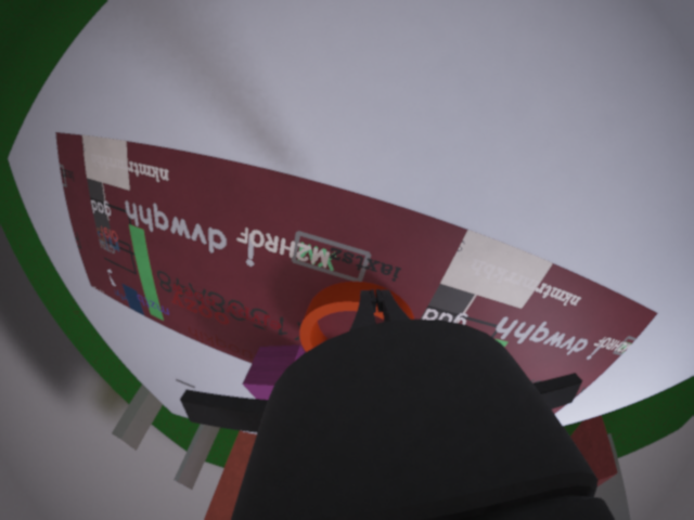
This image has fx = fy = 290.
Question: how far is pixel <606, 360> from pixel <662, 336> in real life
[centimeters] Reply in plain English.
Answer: ~9.5 cm

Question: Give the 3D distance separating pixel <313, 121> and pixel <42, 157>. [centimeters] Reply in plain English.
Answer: ~37.2 cm

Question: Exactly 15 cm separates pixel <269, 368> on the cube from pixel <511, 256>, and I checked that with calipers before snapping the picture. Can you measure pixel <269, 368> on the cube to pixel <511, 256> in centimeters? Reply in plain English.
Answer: I get 15 cm.

